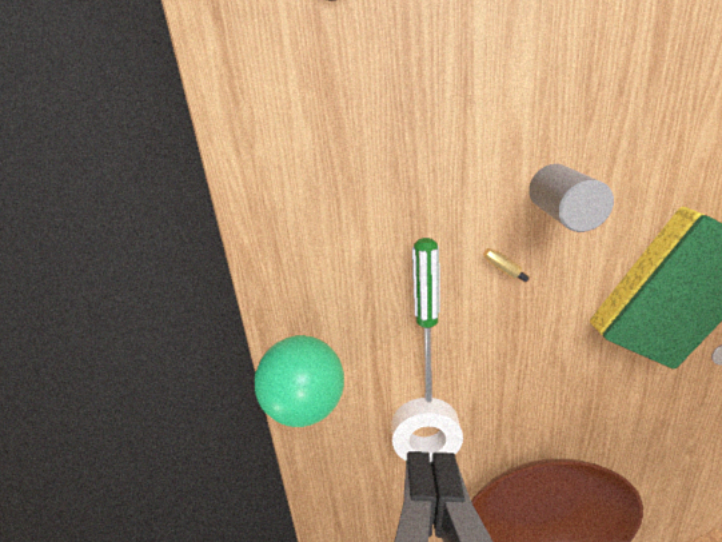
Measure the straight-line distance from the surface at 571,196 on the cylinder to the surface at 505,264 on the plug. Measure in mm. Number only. 75
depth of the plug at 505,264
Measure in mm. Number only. 301
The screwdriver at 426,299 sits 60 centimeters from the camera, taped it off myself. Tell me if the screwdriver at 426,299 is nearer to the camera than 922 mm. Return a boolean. True
